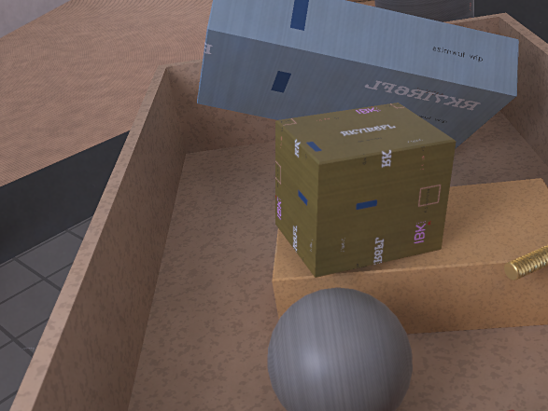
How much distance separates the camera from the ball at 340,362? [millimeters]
245 mm
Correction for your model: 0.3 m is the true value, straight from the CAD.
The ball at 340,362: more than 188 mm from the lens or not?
yes
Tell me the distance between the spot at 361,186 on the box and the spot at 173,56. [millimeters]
3481 mm
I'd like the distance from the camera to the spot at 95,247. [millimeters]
355 mm
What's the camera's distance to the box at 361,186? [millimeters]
340 mm
